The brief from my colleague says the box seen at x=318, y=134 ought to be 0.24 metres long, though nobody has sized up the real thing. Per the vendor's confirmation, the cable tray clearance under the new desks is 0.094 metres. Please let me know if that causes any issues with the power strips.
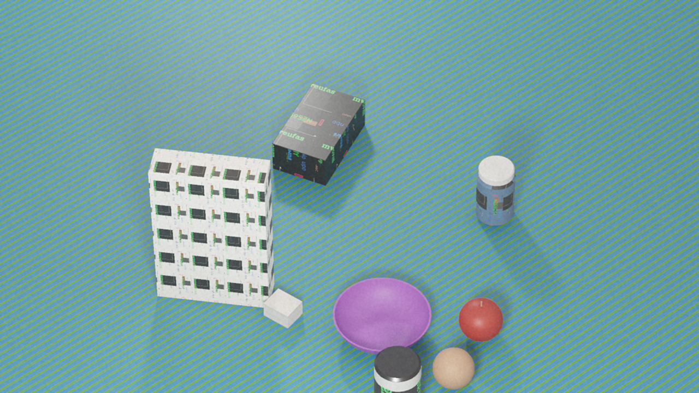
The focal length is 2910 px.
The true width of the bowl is 0.16 metres.
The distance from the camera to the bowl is 4.73 metres.
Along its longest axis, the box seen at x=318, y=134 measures 0.18 metres.
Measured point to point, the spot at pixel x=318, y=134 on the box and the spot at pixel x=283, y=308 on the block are 0.37 metres apart.
